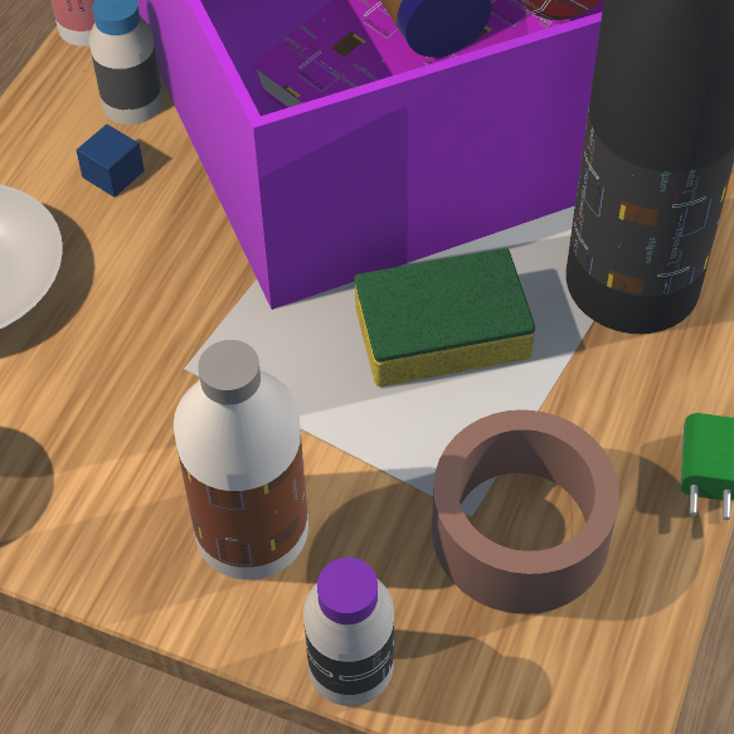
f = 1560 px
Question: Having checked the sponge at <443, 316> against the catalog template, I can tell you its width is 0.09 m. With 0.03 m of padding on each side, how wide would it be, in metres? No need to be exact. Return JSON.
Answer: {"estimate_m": 0.15}

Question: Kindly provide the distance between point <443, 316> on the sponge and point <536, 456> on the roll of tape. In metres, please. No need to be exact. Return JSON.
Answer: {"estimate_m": 0.13}

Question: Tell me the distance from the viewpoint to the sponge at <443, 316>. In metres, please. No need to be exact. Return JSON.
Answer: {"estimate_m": 1.2}

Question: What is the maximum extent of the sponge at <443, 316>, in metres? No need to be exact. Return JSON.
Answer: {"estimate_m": 0.13}

